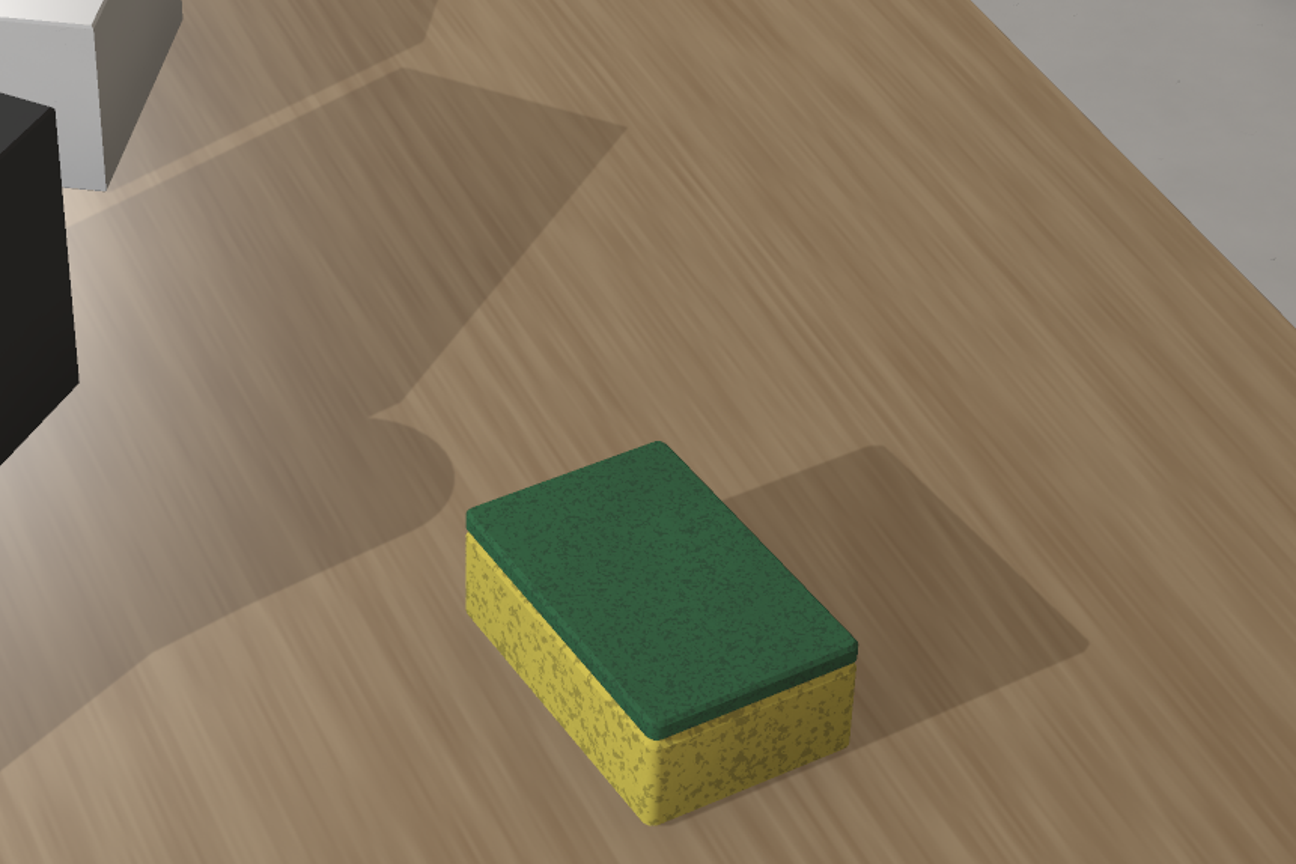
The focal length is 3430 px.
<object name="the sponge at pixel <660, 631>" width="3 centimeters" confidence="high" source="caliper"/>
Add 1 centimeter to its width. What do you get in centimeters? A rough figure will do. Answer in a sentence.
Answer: Going by the figure you gave, it's 4 centimeters.
